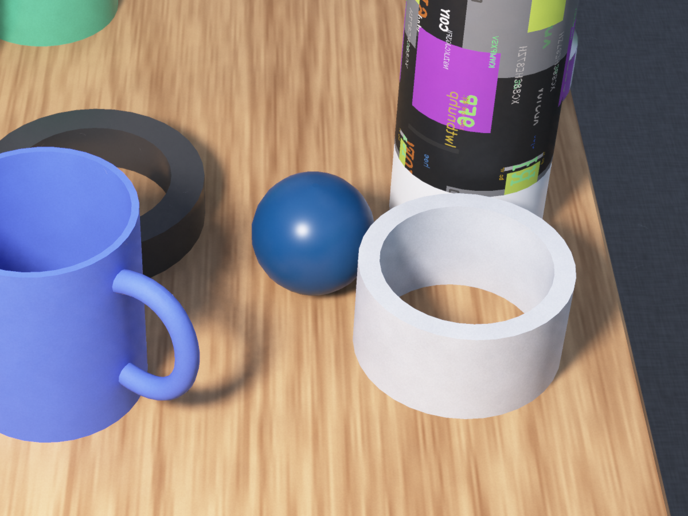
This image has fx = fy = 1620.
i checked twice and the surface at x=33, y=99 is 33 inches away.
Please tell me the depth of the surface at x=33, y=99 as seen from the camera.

33 inches

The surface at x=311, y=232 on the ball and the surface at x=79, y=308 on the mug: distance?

about 4.8 inches

